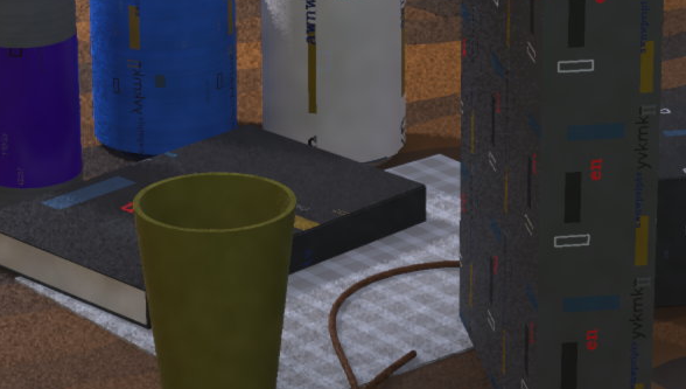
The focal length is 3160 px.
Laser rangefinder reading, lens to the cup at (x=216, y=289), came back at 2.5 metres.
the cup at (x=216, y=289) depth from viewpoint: 2.5 metres.
